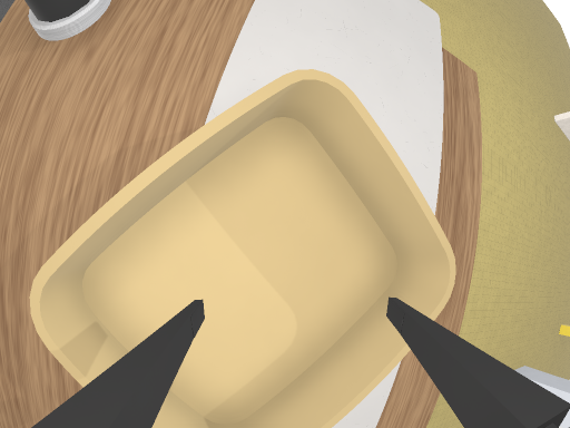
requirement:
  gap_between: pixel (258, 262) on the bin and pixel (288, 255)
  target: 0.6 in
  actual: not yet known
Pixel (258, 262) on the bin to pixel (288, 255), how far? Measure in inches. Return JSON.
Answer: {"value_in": 1}
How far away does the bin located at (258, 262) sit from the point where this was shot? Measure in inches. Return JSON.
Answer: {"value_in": 8.6}
